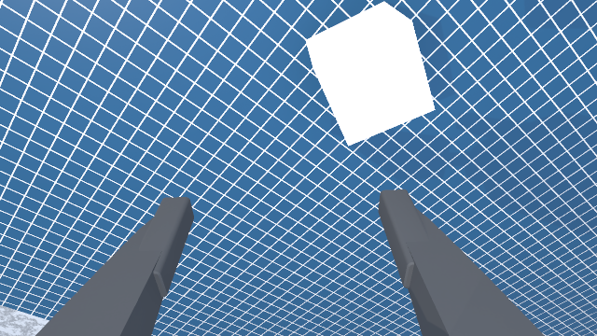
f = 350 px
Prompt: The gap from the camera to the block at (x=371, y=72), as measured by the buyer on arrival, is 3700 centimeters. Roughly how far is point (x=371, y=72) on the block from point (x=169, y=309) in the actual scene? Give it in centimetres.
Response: 34.1 centimeters

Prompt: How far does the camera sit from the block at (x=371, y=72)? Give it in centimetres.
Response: 3700 centimeters can't be right. It looks like about 19.1 centimeters.

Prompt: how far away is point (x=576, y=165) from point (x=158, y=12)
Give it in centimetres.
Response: 35.4 centimeters

